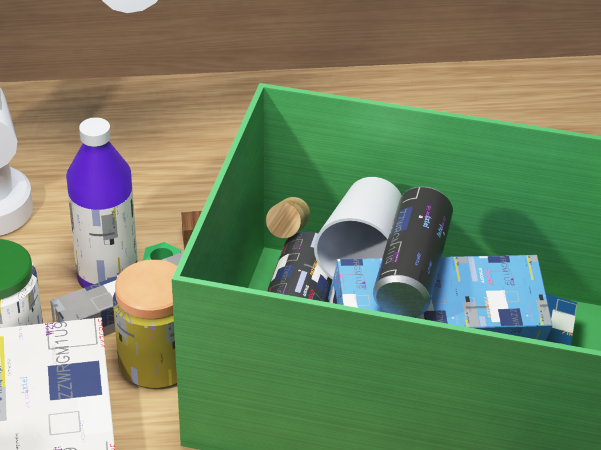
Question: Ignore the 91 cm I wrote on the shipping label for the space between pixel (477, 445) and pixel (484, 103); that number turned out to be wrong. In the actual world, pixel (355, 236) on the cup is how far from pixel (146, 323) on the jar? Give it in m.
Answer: About 0.24 meters.

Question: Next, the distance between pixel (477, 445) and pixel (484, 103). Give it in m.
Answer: About 0.63 meters.

